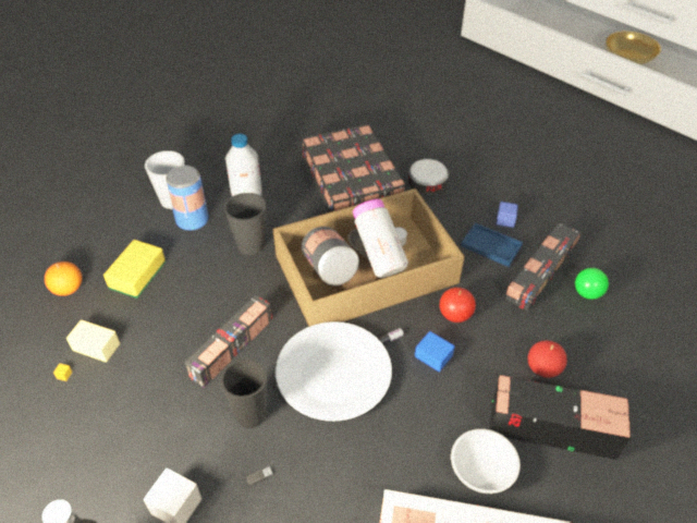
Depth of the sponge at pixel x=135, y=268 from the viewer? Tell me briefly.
The z-distance from the camera to the sponge at pixel x=135, y=268 is 1272 millimeters.

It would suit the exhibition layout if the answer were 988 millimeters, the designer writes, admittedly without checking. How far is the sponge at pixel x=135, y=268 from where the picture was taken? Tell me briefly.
Along the camera's viewing axis, the sponge at pixel x=135, y=268 is 1272 millimeters out.

